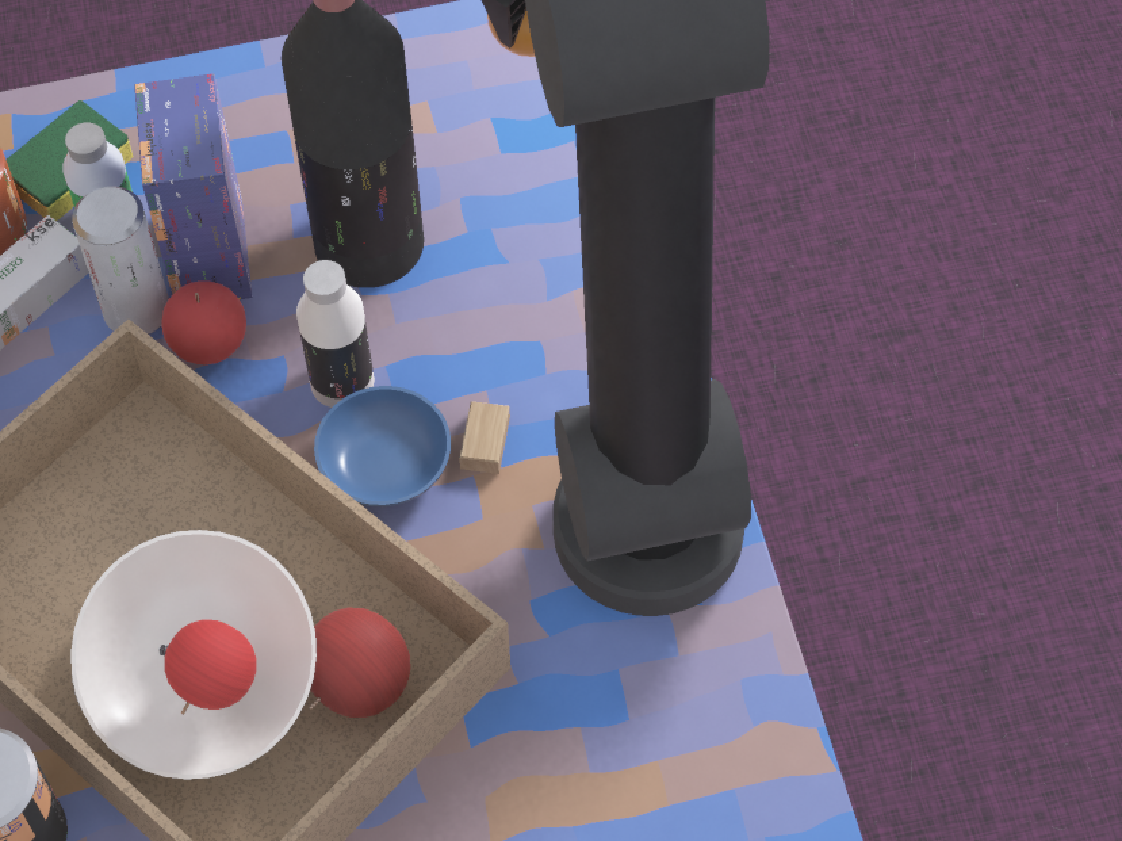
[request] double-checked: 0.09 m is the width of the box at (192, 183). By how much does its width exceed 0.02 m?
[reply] Going by the figure you gave, it's 0.07 m.
